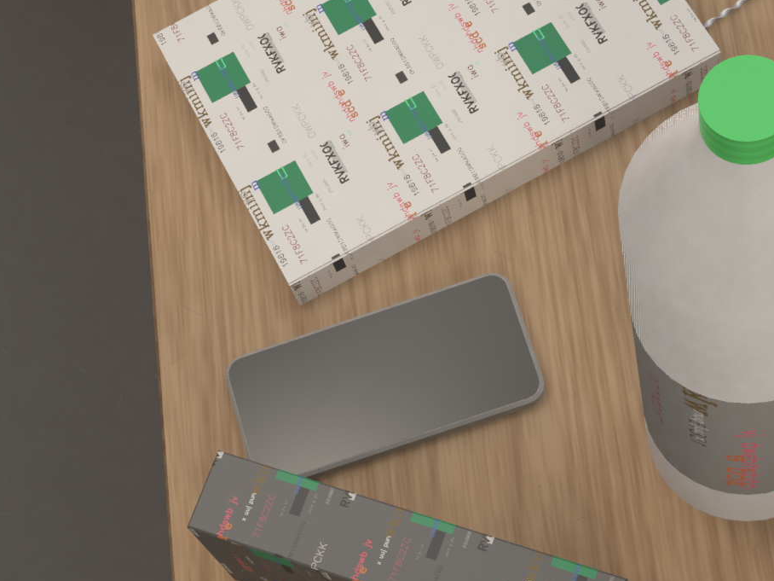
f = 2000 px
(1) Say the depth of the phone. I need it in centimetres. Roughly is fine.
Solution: 93 cm or so.
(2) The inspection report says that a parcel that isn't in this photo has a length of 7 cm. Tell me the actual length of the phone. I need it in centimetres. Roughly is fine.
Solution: That's around 14 cm.
